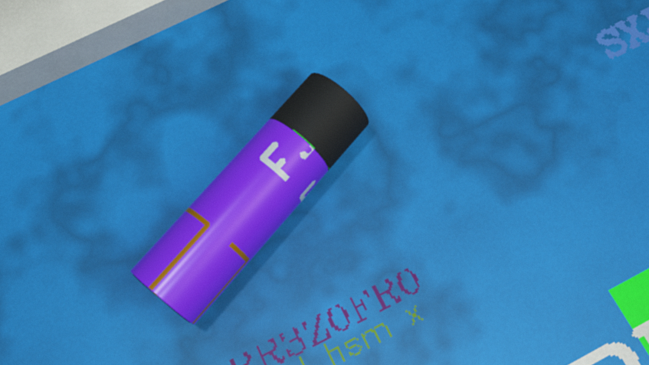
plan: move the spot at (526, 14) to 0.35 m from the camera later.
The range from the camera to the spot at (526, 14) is 0.24 m.
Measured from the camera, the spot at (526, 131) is 0.22 m away.
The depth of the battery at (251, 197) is 0.2 m.
